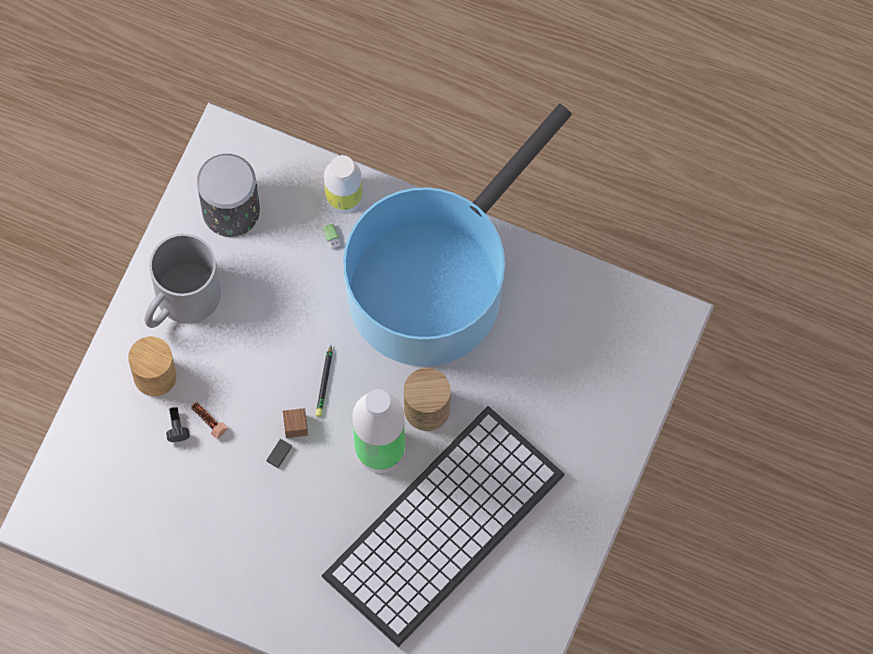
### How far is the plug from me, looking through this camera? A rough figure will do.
4.2m

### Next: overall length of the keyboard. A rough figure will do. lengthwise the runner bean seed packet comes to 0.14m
0.3m

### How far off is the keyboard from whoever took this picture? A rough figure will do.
4m

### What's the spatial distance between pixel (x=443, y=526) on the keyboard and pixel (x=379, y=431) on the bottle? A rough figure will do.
0.2m

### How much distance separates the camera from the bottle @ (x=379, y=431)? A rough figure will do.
3.9m

